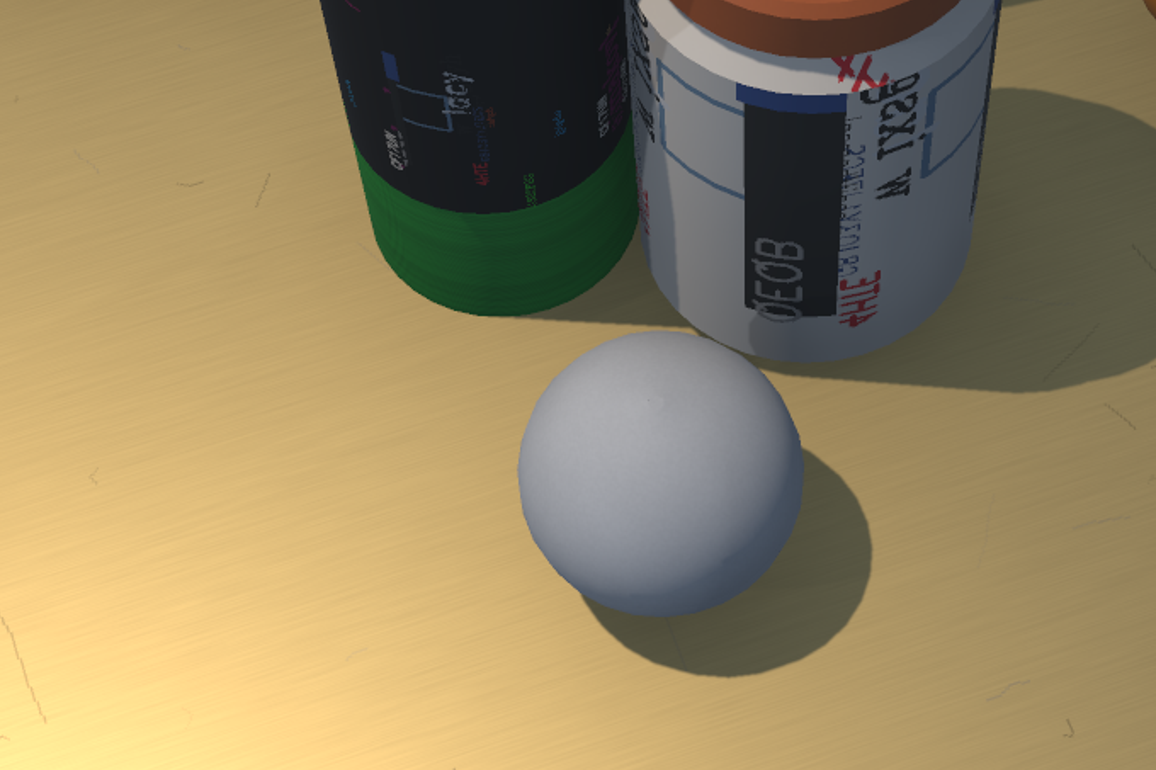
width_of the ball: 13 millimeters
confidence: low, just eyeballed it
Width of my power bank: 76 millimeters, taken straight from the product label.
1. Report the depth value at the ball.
507 millimeters
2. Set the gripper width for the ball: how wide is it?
55 millimeters
